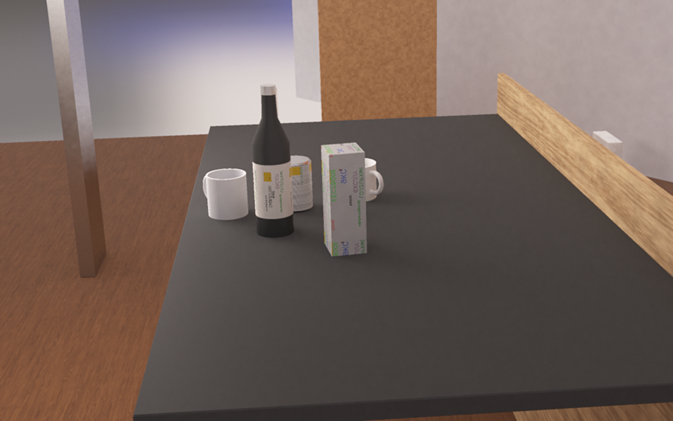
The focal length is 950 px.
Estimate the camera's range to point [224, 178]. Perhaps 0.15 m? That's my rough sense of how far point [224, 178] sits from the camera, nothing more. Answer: Estimated at 2.07 m.
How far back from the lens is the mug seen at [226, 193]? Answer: Maybe 2 m.
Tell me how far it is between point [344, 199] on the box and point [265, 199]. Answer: 0.2 m
